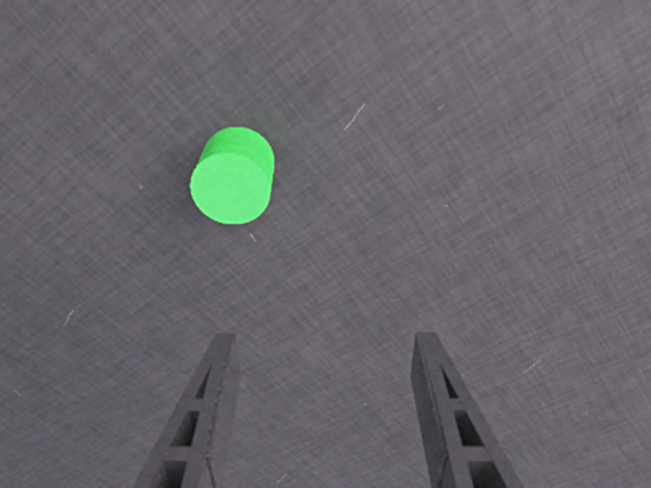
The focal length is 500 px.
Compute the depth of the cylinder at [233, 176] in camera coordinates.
0.176 meters.
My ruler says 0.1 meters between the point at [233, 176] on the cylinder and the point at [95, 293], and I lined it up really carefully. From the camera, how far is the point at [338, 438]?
0.277 meters.
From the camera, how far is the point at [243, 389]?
0.253 meters.
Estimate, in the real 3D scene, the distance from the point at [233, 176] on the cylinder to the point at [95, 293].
0.1 meters.
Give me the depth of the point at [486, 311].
0.228 meters.
